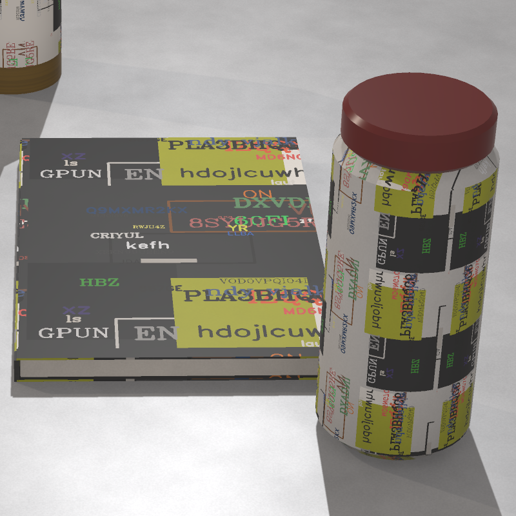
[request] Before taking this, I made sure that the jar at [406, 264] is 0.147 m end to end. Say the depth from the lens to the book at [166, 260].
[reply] 0.927 m.
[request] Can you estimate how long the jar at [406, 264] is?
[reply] 0.147 m.
